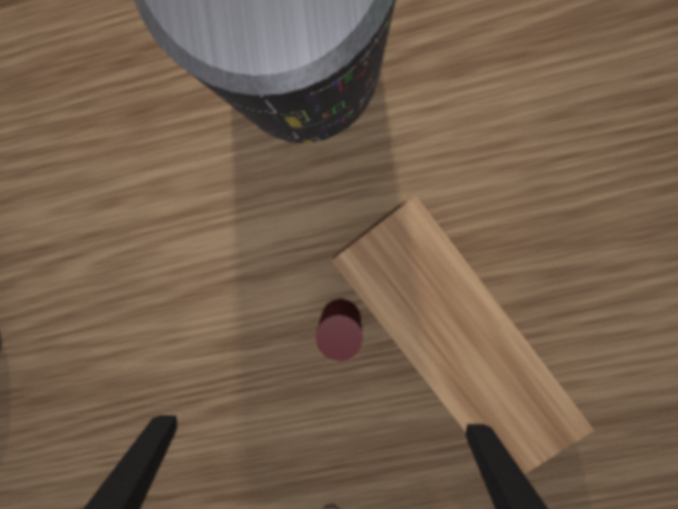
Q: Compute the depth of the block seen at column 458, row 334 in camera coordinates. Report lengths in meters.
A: 0.208 m
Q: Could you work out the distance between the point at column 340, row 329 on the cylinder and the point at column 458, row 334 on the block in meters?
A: 0.056 m
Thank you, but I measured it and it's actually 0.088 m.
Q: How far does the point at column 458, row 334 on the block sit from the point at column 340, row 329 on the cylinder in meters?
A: 0.088 m
